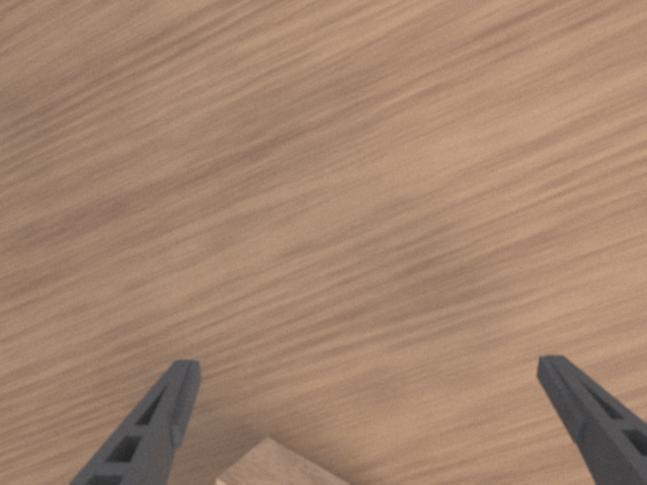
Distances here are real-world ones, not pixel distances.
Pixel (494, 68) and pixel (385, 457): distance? 10.8 cm
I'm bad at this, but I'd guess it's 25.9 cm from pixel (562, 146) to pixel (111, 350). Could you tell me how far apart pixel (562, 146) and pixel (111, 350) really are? 14.3 cm
